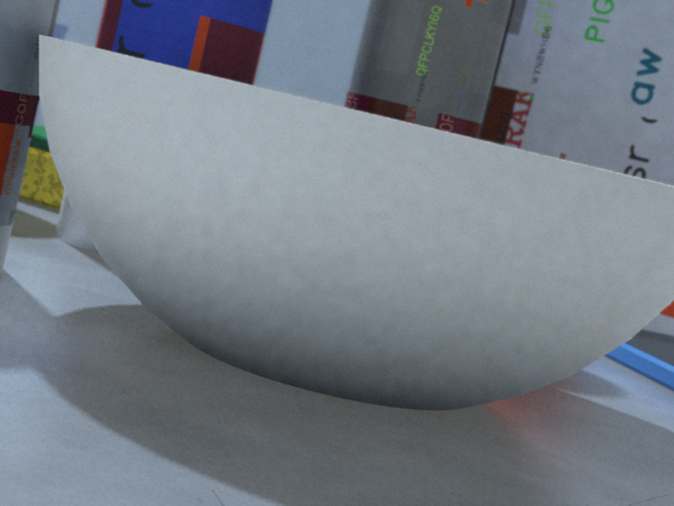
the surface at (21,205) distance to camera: 0.562 m
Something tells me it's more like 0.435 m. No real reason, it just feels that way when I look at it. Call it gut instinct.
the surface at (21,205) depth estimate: 0.562 m
